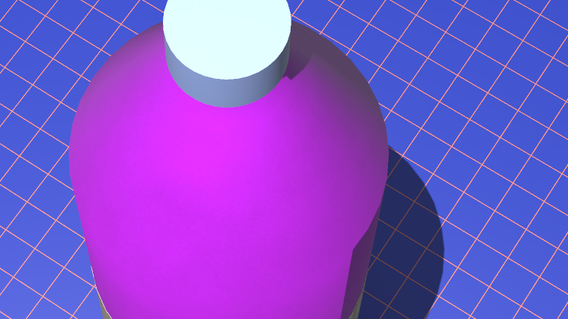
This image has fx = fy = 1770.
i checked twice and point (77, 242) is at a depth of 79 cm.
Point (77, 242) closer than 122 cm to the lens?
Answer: yes
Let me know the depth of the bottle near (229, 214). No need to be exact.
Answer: approx. 49 cm
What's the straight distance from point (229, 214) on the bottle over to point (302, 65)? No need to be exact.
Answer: approx. 5 cm
